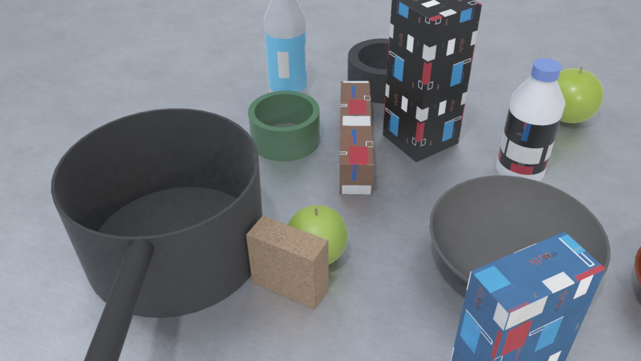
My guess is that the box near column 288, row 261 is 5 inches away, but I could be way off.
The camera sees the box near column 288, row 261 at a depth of 23 inches.
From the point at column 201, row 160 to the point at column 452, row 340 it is 14 inches.
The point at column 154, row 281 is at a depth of 22 inches.
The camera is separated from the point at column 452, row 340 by 23 inches.
